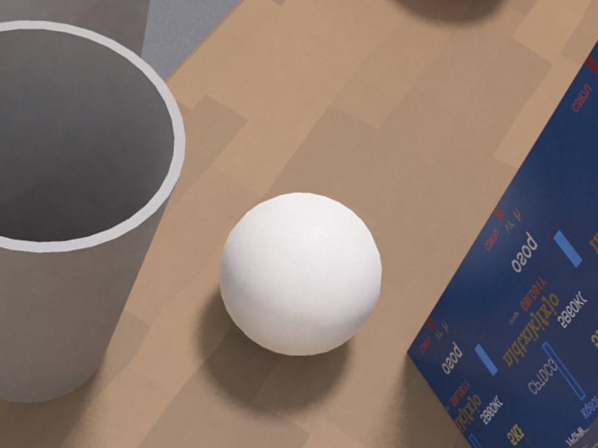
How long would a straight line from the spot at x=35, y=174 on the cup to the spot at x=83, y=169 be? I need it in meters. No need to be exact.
0.02 metres

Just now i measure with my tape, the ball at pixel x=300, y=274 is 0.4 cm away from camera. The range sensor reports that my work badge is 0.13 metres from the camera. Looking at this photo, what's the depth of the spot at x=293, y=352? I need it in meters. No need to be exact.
0.42 metres

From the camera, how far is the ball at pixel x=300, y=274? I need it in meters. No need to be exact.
About 0.4 metres, going by the photo. Is 0.4 cm a typo?

